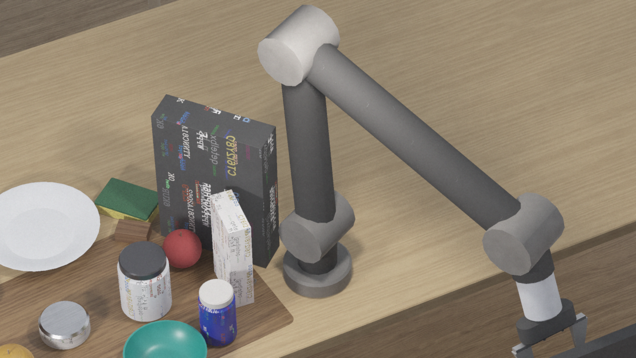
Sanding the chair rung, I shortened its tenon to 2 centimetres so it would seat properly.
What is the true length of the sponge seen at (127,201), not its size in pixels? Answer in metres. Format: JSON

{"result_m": 0.11}

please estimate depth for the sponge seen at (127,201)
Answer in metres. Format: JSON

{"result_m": 3.95}

